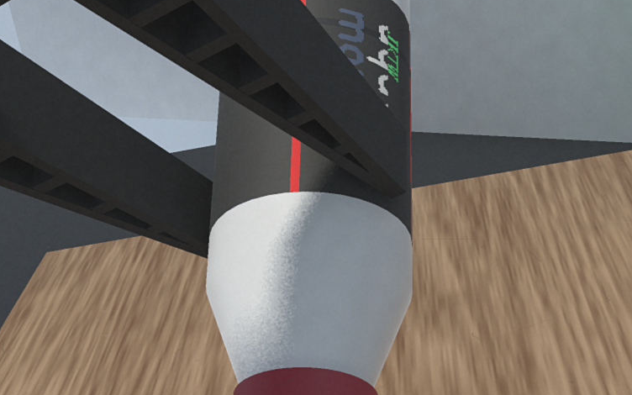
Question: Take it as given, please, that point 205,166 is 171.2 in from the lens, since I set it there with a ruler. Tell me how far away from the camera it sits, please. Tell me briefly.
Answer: From what you told me, 171.2 in.

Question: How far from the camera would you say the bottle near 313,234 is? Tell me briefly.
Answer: The camera is 11.5 in from the bottle near 313,234.

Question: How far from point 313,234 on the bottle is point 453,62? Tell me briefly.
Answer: I get 150.4 in.

